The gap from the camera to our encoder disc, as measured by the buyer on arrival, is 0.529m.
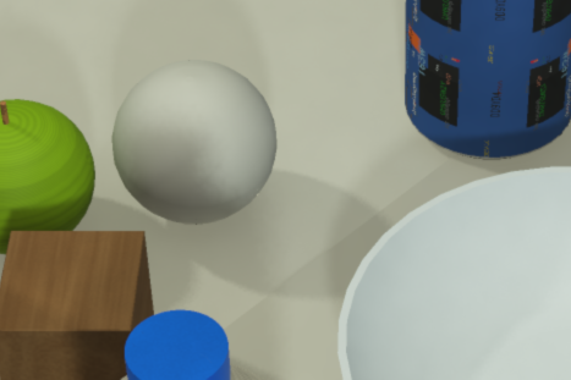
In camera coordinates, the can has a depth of 0.76m.
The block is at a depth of 0.688m.
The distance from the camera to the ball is 0.747m.
